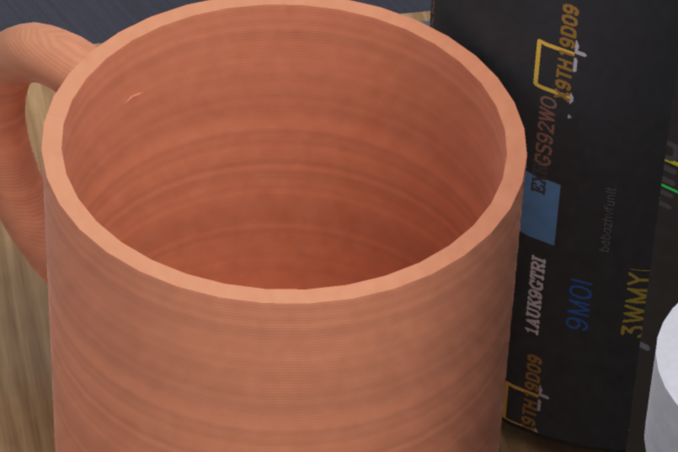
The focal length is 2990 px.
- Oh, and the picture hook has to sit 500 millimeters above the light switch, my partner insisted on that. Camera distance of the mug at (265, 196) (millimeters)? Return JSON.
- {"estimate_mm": 509}
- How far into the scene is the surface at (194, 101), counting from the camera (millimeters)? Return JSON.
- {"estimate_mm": 491}
